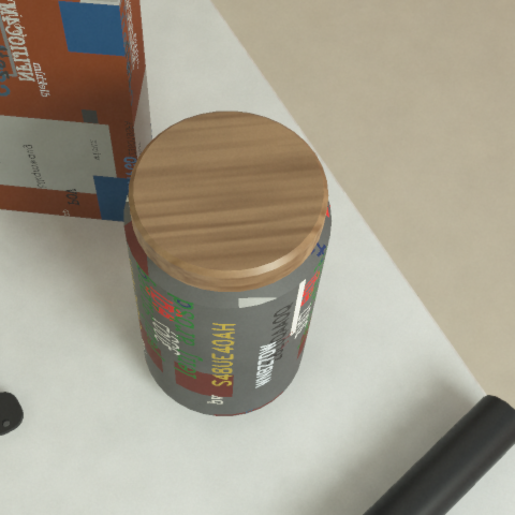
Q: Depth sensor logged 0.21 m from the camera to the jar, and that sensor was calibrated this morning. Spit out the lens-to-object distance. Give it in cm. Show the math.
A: Distance from the camera = 21.0 cm (as stated)
There's nothing to calculate: the depth is 21.0 cm.
